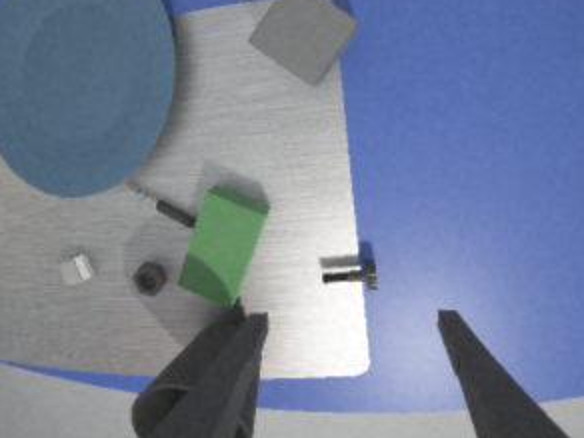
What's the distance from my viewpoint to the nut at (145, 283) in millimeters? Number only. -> 401
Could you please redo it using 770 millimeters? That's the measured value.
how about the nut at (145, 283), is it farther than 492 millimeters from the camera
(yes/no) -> yes
